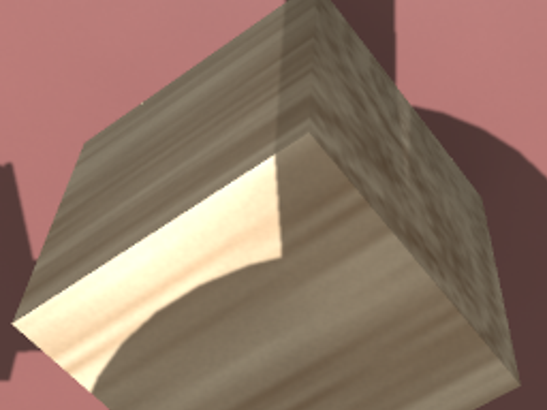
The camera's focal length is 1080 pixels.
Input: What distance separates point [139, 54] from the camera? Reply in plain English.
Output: Point [139, 54] is at a depth of 16.7 cm.
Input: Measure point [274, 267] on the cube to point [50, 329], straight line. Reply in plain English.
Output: Between point [274, 267] on the cube and point [50, 329], the distance is 3 cm.
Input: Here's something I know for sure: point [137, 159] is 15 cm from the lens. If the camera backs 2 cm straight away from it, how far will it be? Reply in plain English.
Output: Going by the figure you gave, it's 17 cm.
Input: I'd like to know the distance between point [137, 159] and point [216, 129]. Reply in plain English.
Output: Measured point to point, point [137, 159] and point [216, 129] are 1.7 cm apart.
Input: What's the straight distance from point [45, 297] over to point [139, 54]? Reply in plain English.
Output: Measured point to point, point [45, 297] and point [139, 54] are 4.6 cm apart.
